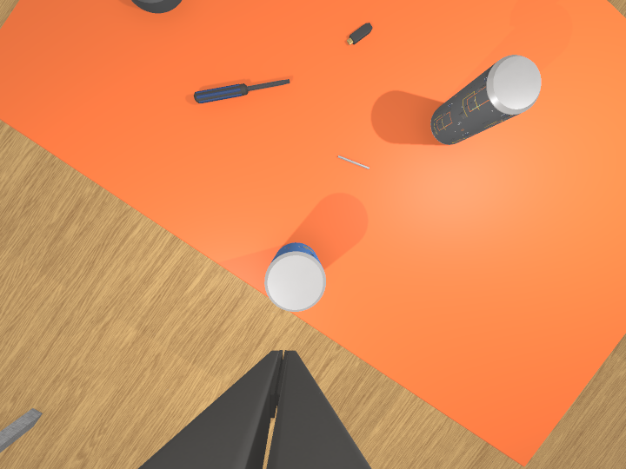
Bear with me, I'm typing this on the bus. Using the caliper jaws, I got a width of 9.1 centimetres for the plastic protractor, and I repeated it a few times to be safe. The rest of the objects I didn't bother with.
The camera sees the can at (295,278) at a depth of 27.7 centimetres.
